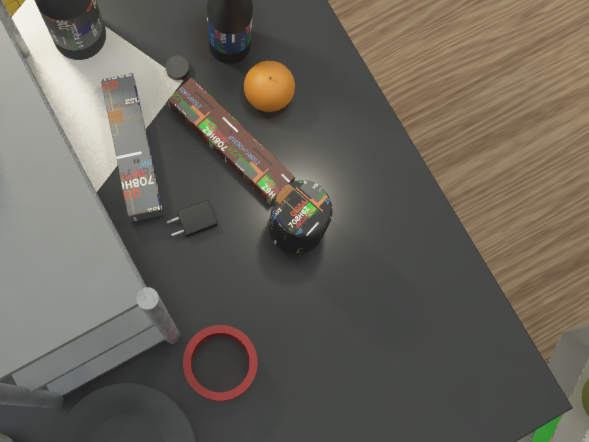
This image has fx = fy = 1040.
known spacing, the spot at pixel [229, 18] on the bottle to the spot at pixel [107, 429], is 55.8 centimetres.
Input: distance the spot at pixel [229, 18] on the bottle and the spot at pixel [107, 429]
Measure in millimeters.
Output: 558
